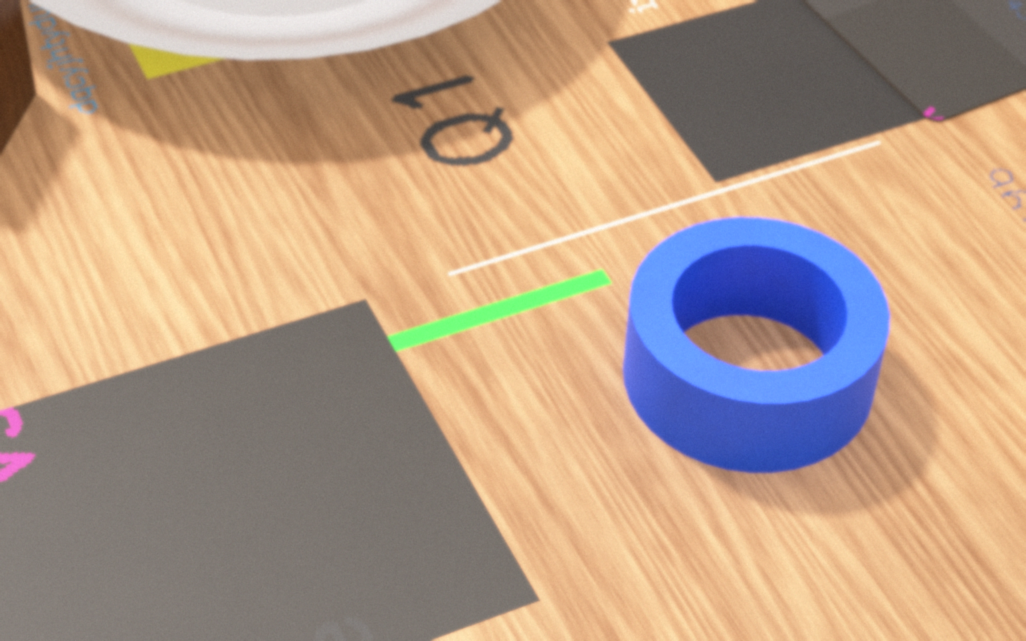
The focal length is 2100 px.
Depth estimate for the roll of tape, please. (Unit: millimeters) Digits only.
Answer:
365
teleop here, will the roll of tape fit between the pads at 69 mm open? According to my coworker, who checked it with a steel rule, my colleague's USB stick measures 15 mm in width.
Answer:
yes
